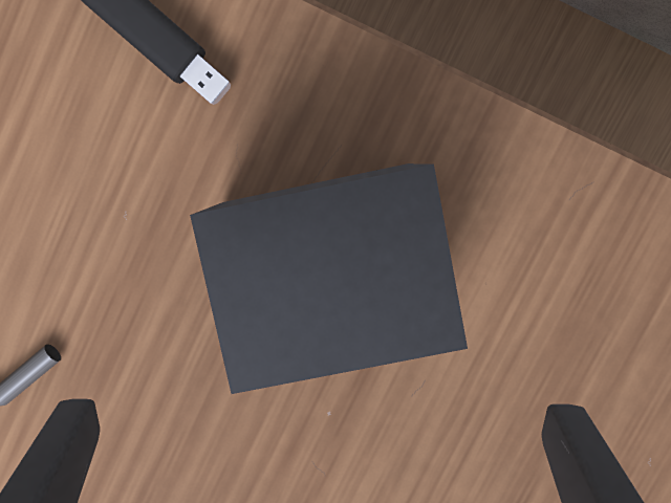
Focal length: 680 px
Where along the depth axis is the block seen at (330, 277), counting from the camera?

6.3 inches

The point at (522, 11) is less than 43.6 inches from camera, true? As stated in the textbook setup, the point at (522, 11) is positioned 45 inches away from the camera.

No

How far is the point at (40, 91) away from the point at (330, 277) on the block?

4.6 inches

